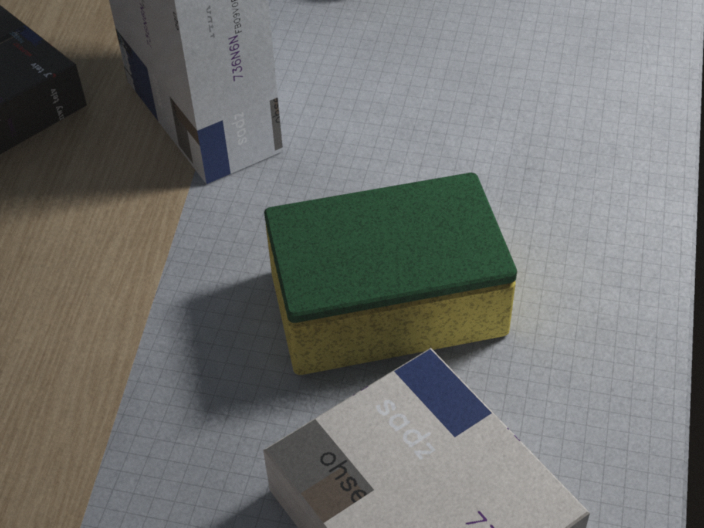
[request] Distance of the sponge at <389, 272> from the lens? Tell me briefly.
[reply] Its depth is about 432 mm.
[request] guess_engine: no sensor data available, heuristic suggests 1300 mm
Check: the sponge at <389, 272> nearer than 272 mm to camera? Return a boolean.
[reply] False
